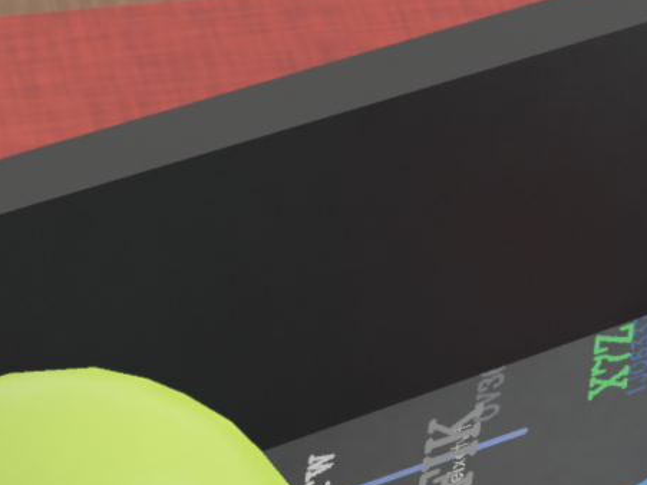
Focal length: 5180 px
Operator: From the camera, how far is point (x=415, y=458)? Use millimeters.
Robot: 702 millimetres.
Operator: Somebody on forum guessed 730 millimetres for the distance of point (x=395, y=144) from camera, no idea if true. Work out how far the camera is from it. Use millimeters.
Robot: 723 millimetres.
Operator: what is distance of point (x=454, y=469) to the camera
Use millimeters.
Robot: 695 millimetres.
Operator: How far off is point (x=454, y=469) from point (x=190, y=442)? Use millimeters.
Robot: 73 millimetres.
